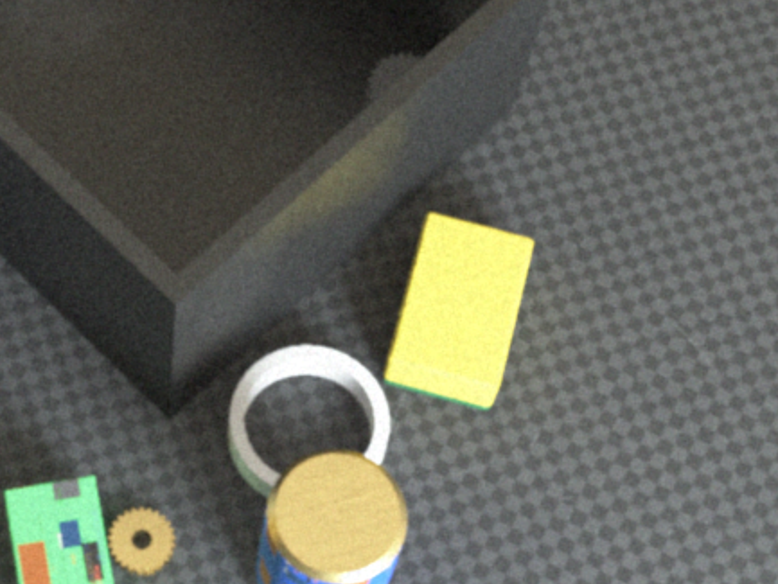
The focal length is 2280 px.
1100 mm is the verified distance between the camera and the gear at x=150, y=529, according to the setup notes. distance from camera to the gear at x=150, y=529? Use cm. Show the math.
Distance from the camera = 110.0 cm (from the question)
So the depth is 110.0 cm.
